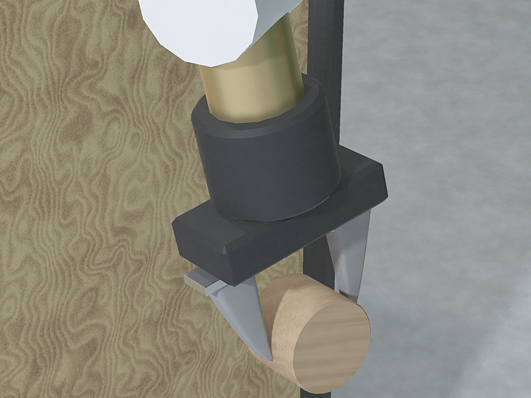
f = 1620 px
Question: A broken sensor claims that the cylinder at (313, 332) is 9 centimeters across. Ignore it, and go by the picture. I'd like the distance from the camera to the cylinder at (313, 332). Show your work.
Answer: Physical size ~ 6.6 cm
Edges: (261, 307), (361, 363)
Size in the image = sqrt((361 - 261)**2 + (363 - 307)**2) = 115 px
Distance = focal length * physical size / size in the image = 1620 * 6.6 / 115 = 93.0 cm
